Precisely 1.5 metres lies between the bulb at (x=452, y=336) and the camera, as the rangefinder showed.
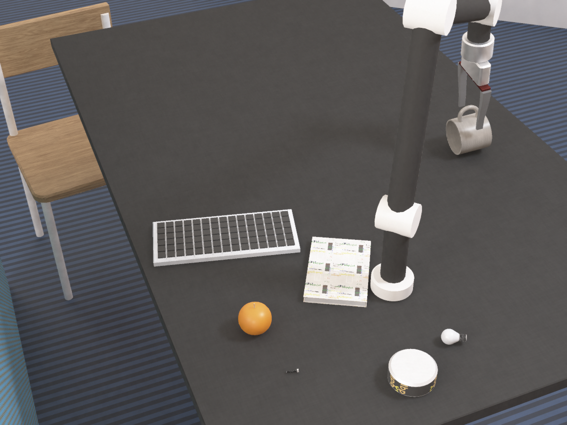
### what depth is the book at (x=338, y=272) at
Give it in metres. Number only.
1.6

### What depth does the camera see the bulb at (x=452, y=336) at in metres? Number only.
1.5

